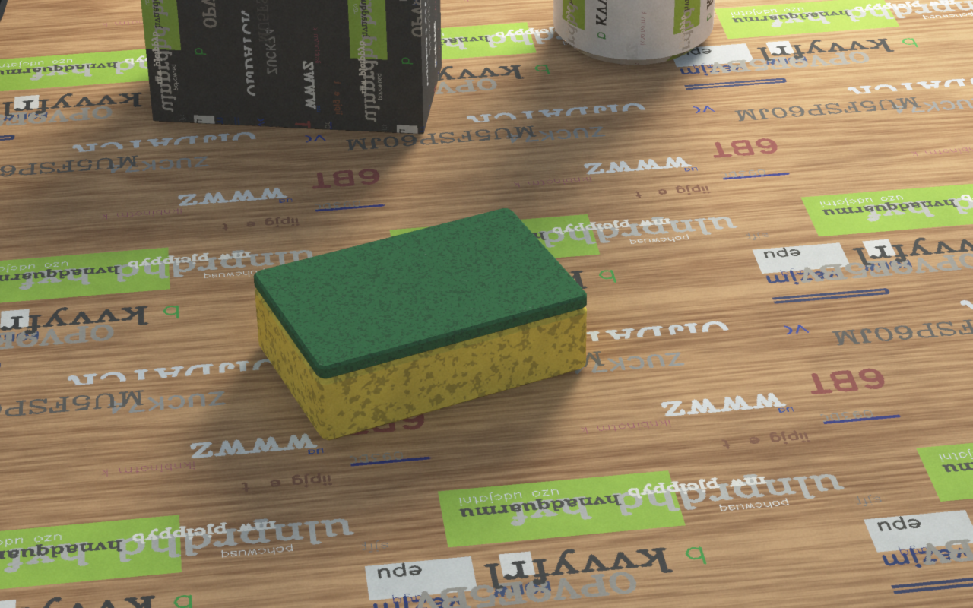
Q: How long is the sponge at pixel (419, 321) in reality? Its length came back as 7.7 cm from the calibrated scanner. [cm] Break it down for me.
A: Real span = 7.7 cm (given)
No estimate is needed, so the answer is 7.7 cm.
